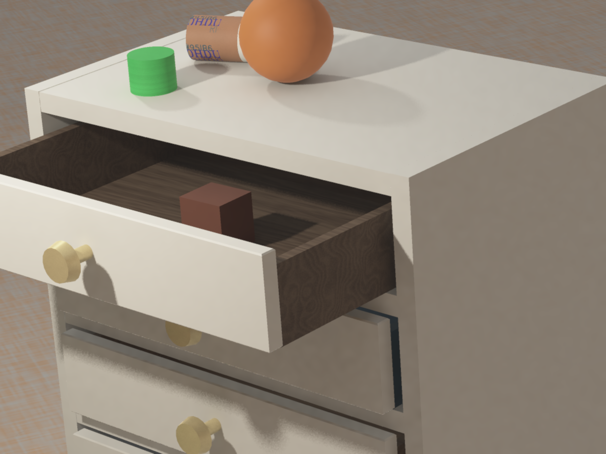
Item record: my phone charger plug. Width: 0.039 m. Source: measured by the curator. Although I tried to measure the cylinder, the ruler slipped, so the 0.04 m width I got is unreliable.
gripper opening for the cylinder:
0.03 m.
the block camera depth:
1.47 m.
